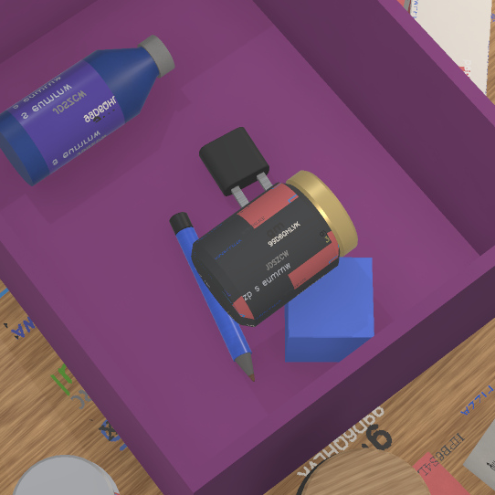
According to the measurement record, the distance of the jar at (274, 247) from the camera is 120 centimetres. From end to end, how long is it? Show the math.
Depth = 120.0 cm (from the question)
Edge pixels: (212, 293), (338, 200)
Size in the image = √((338 - 212)² + (293 - 200)²) = 157 px
Focal length ≈ 1390 px
Physical size = depth · size in the image / focal length = 120.0 · 157 / 1390 = 13.6 cm
